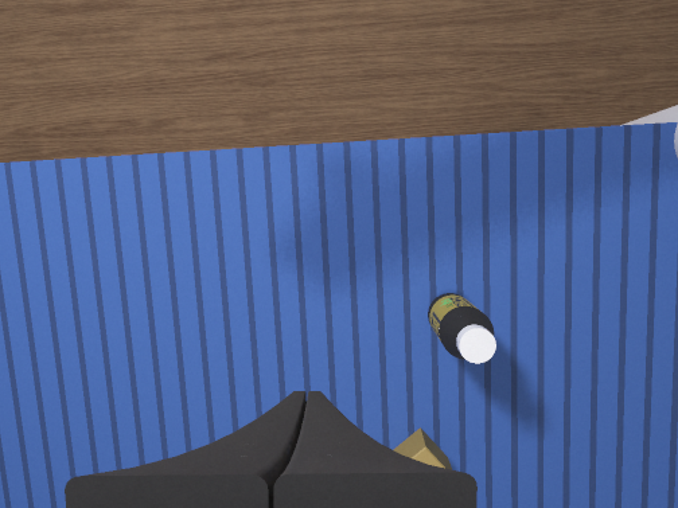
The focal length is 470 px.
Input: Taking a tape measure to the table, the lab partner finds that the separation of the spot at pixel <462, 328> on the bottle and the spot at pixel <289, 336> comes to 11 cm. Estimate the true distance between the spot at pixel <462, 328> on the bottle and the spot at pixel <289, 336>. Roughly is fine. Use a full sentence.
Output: Taking depth into account, the spot at pixel <462, 328> on the bottle and the spot at pixel <289, 336> are 11 cm apart.
